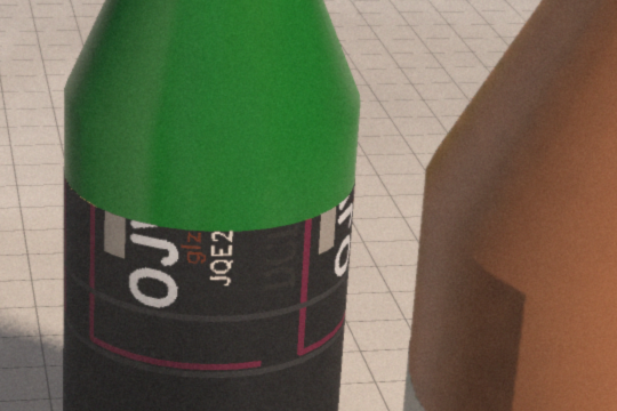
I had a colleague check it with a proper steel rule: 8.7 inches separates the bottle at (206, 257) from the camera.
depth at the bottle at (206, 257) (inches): 8.7
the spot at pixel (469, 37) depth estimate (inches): 19.6
